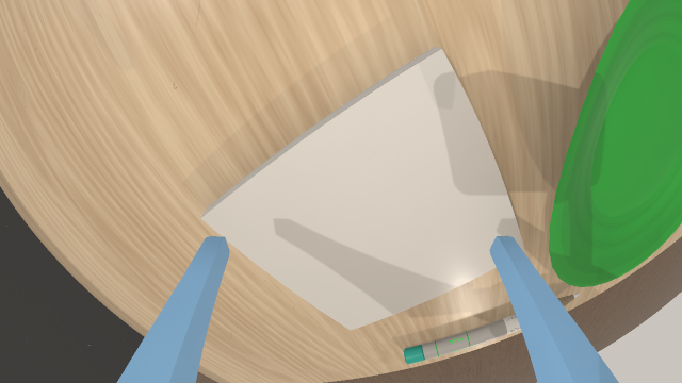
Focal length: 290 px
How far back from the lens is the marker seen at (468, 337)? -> Roughly 16.6 centimetres
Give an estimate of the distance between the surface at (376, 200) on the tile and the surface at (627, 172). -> Roughly 13.6 centimetres
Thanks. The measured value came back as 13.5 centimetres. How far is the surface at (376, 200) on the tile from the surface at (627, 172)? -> 13.5 centimetres
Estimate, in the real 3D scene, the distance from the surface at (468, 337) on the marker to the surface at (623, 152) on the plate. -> Roughly 14.9 centimetres
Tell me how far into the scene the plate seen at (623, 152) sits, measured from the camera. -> Roughly 8.9 centimetres
